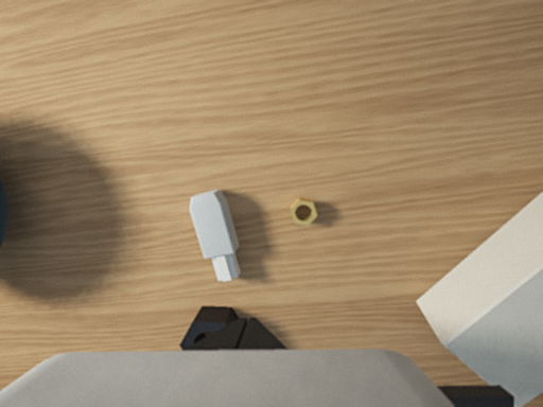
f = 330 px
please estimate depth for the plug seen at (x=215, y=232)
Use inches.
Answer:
6.9 inches
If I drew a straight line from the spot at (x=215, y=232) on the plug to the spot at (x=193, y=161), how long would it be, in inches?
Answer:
1.6 inches
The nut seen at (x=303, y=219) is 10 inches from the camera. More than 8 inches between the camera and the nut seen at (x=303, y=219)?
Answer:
yes
